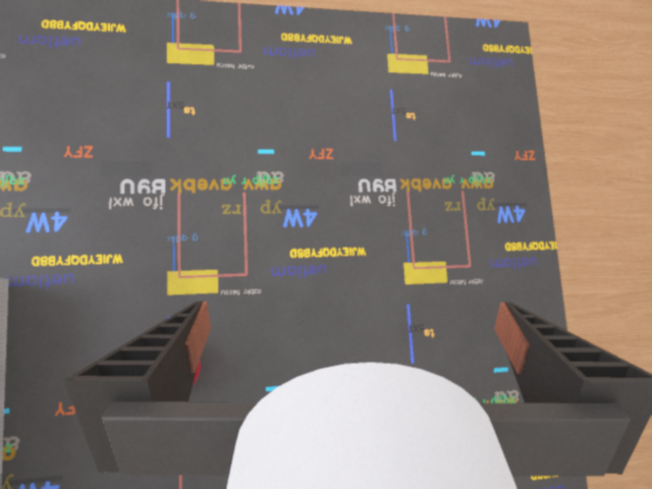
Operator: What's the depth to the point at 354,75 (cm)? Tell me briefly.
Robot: Relative to the camera, the point at 354,75 sits at a depth of 42.4 cm.
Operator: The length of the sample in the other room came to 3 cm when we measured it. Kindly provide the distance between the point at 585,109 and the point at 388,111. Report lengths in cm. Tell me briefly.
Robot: Measured point to point, the point at 585,109 and the point at 388,111 are 116.2 cm apart.
